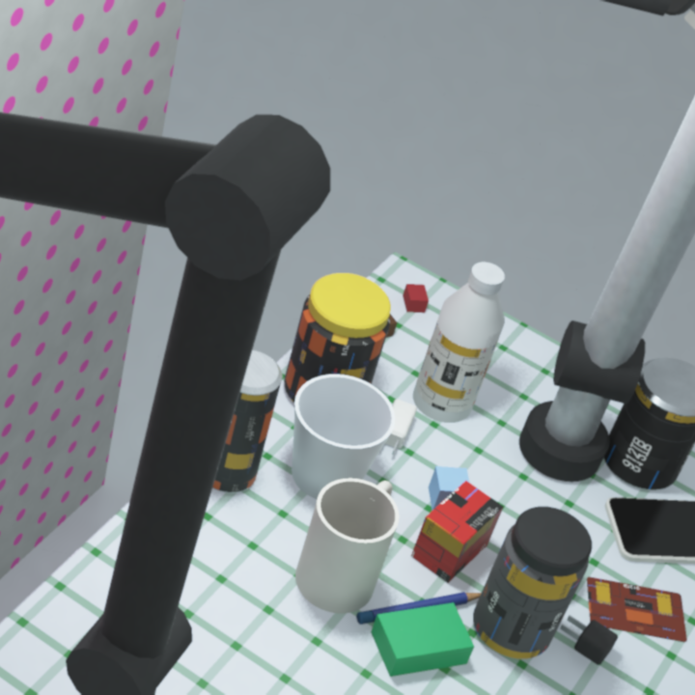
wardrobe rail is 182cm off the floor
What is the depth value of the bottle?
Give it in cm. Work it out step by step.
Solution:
Physical span ≈ 5.7 cm
Endpoints: (434, 331), (493, 352)
Apparent span = √((493 - 434)² + (352 - 331)²) = 63 px
Focal length ≈ 1650 px
Depth = focal length × physical span / apparent span = 1650 × 5.7 / 63 = 149.3 cm
